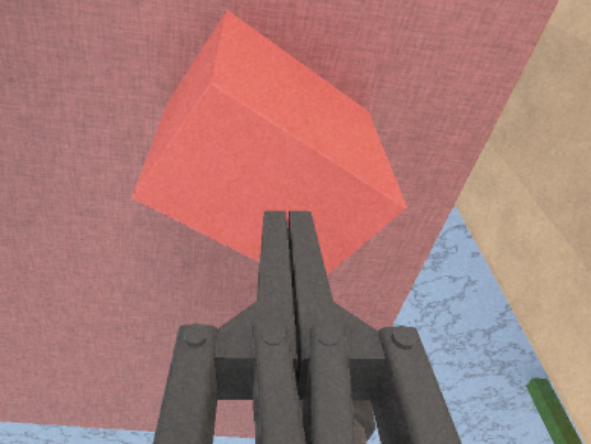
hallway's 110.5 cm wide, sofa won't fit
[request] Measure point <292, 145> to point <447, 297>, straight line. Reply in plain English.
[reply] They're about 148 cm apart.
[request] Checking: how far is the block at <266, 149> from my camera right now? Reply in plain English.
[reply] Around 14.4 cm.
